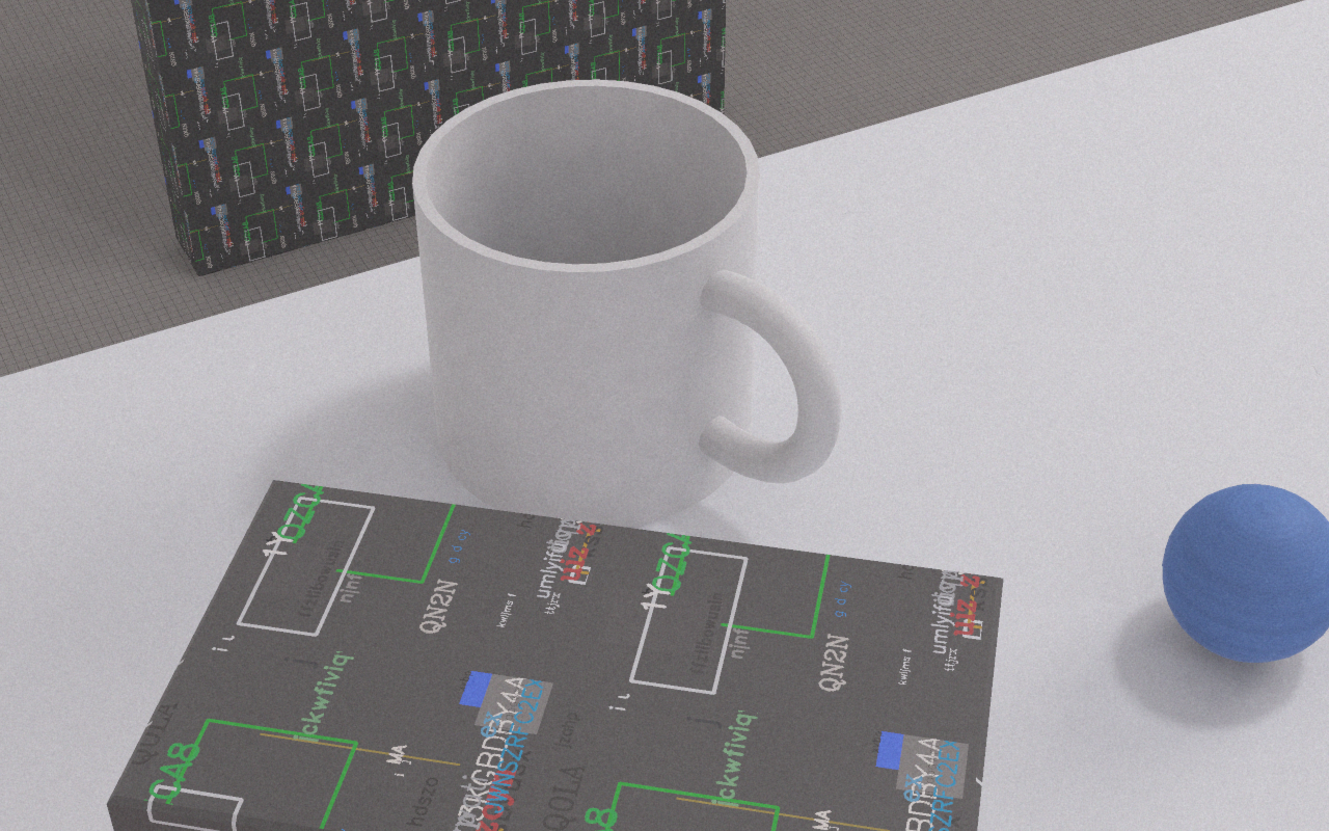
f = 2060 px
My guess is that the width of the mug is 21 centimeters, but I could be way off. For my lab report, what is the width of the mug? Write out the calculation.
Depth ≈ 48.7 cm
Edges: (429, 348), (756, 257)
Span in the image = √((756 − 429)² + (348 − 257)²) = 339 px
Actual span = depth × span in the image / focal length = 48.7 × 339 / 2060 = 8.0 cm
